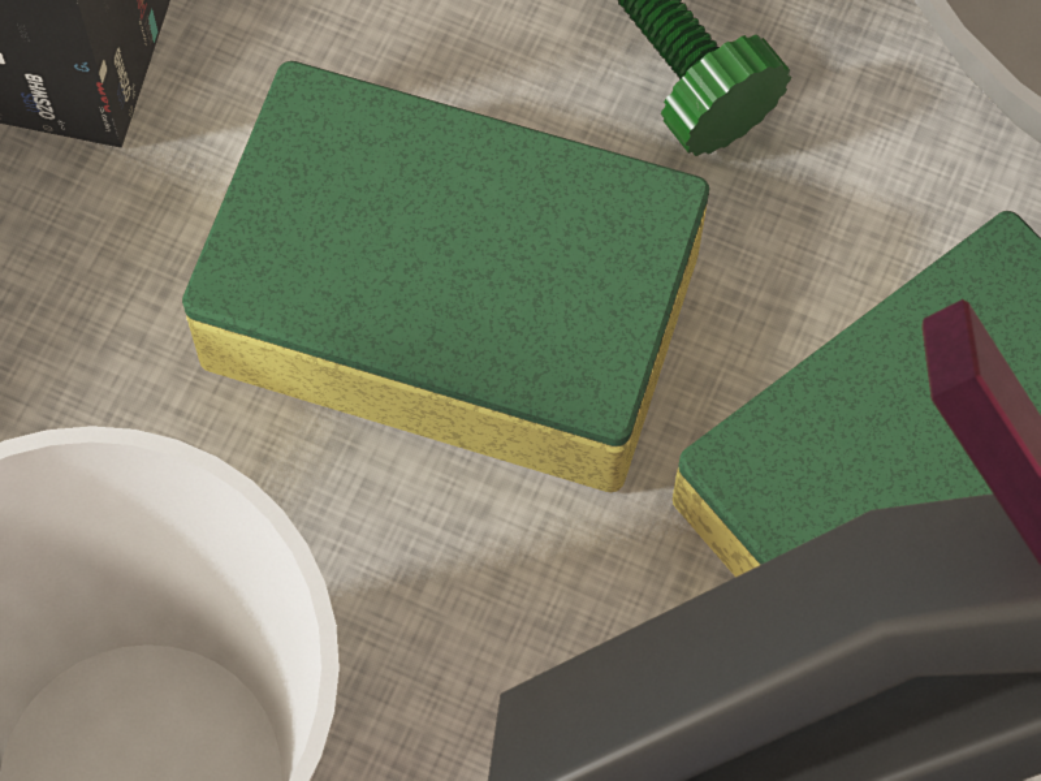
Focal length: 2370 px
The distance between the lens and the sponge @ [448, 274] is 486 mm.
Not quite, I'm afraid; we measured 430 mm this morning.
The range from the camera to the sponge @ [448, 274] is 430 mm.
